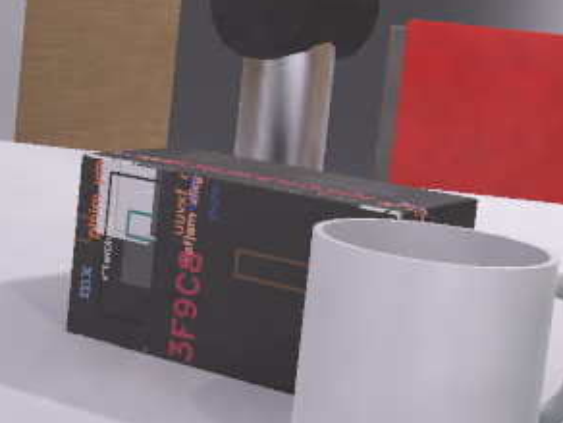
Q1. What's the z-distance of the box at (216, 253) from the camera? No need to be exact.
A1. 63 cm

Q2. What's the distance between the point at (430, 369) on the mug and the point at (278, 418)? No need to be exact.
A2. 12 cm

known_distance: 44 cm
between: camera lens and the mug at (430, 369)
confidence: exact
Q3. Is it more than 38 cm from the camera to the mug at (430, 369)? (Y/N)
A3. Y

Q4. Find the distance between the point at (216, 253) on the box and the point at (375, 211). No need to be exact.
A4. 8 cm

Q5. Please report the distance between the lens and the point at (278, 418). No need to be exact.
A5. 54 cm

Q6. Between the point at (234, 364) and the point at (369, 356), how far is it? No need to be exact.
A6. 15 cm

